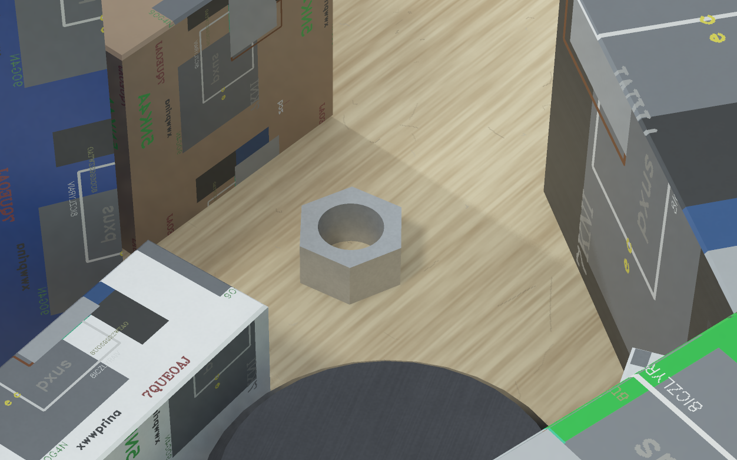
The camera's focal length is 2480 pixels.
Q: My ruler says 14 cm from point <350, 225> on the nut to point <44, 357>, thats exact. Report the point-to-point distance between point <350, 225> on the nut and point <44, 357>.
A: 14 cm
